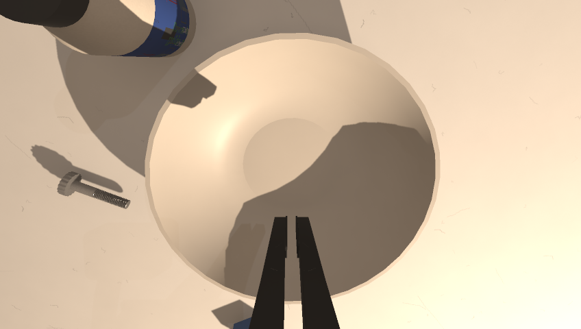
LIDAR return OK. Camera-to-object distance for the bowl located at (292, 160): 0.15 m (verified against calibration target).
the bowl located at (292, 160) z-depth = 0.15 m
